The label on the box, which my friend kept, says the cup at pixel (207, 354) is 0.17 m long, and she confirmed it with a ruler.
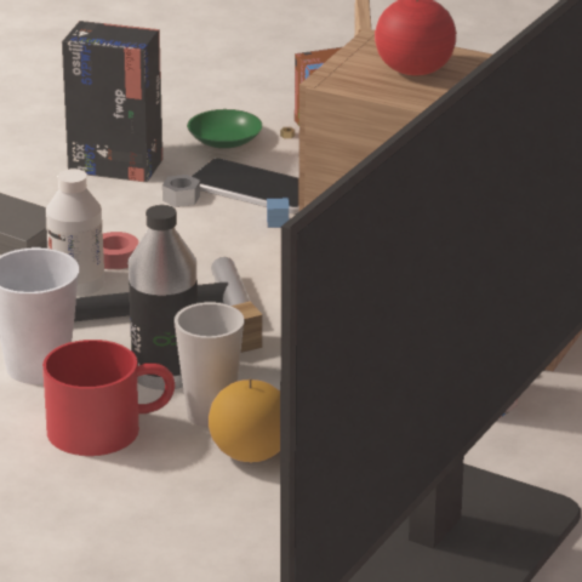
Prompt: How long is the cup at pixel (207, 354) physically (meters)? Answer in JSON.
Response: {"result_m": 0.17}

